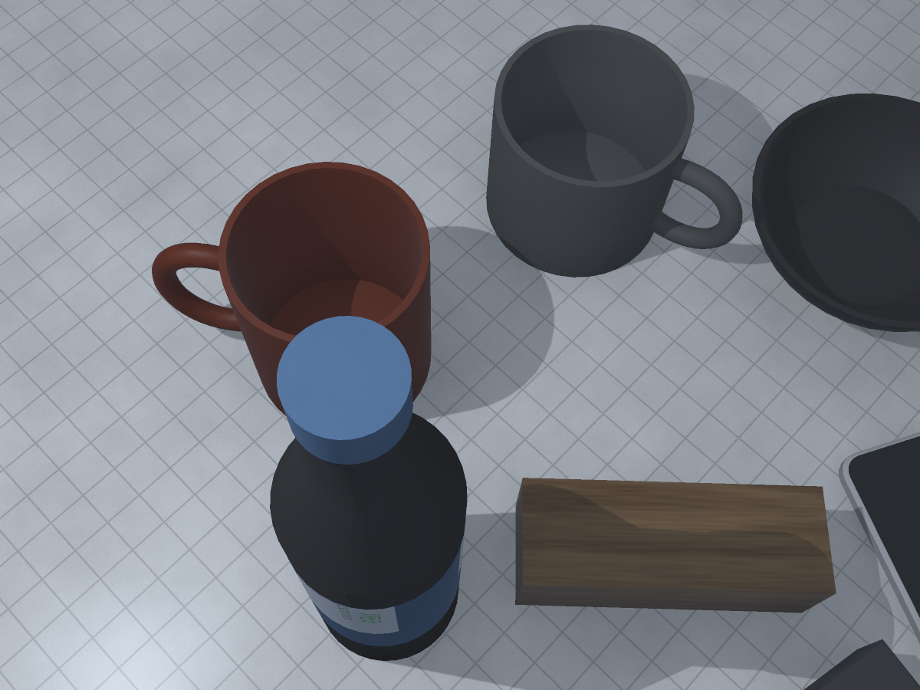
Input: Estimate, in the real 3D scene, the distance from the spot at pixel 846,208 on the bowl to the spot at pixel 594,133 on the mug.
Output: Approx. 13.2 cm
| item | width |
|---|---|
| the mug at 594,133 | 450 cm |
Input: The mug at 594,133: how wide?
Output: That 450 cm doesn't fit this picture. I'd estimate 9.4 cm.
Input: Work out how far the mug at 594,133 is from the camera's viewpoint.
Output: Approx. 53.5 cm
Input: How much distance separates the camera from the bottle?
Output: Approx. 25.9 cm
